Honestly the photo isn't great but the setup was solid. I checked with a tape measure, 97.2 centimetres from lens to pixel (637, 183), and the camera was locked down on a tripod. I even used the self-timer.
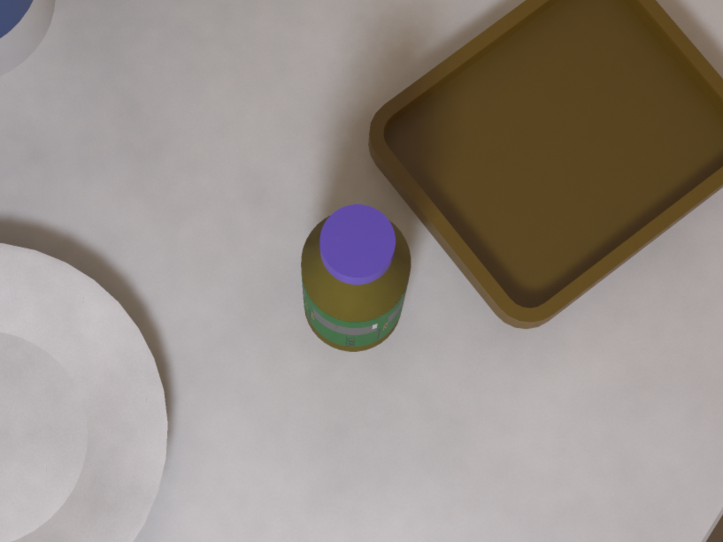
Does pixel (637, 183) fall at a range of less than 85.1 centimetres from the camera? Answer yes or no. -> no
